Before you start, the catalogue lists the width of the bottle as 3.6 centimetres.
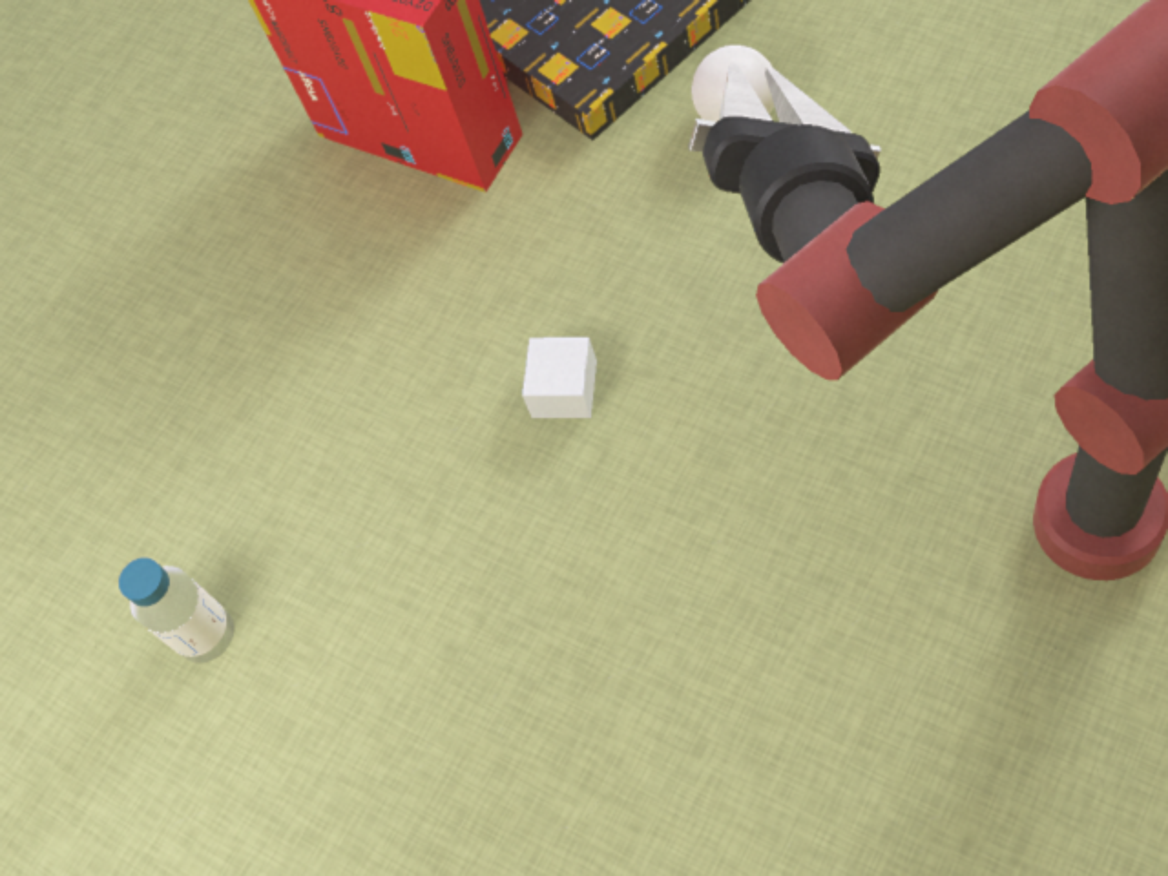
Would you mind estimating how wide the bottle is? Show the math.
Actual size = 3.6 cm, as given
So the width is 3.6 cm.
